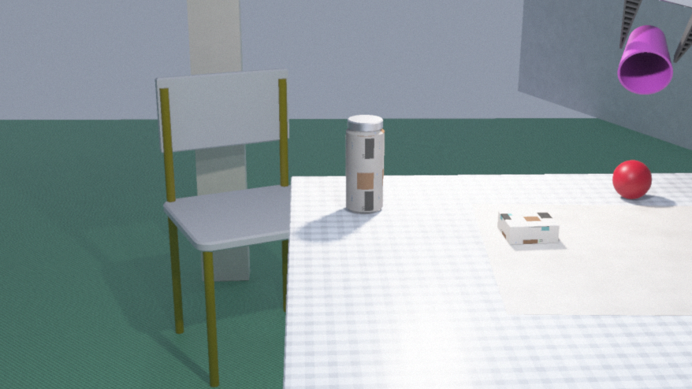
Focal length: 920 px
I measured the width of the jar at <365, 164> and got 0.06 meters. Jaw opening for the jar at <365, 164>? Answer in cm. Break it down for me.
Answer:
Actual size = 6.0 cm (from the question)
No estimate is needed, so the answer is 6.0 cm.
